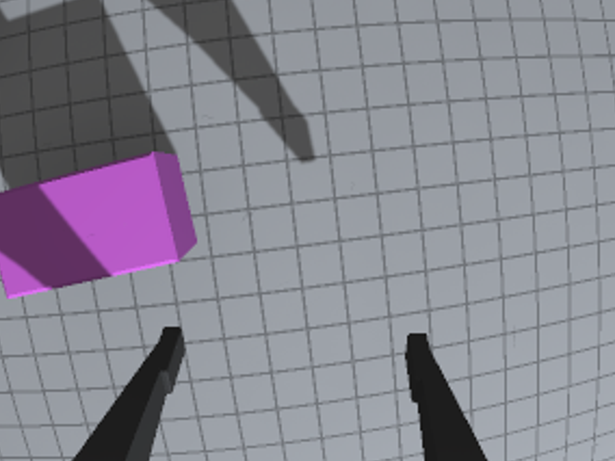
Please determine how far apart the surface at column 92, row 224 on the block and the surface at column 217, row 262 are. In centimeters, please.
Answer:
Around 5.9cm.
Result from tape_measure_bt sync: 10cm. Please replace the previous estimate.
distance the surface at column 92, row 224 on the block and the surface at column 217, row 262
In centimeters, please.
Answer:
Straight line: 10cm.
